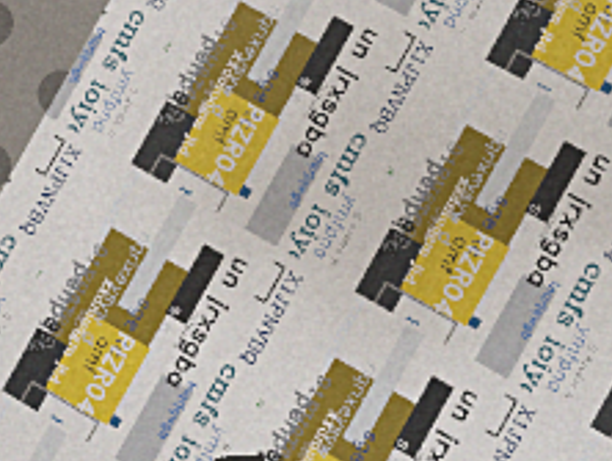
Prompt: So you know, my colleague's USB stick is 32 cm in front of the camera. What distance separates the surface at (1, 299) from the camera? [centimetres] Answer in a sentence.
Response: The depth is 21.1 cm.

